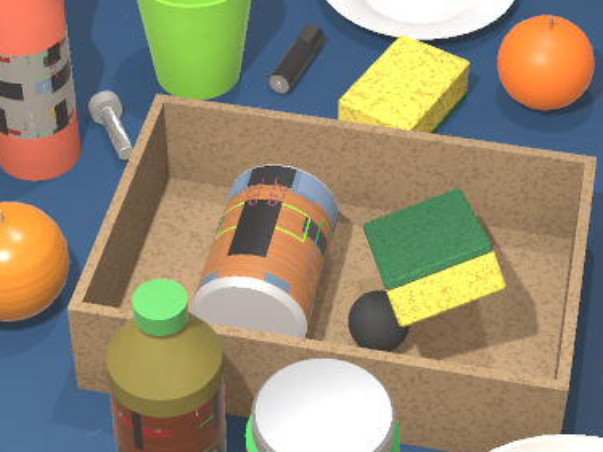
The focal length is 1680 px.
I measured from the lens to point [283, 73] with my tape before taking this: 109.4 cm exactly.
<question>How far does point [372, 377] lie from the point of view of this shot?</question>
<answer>77 cm.</answer>
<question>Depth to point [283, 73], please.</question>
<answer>109.4 cm.</answer>
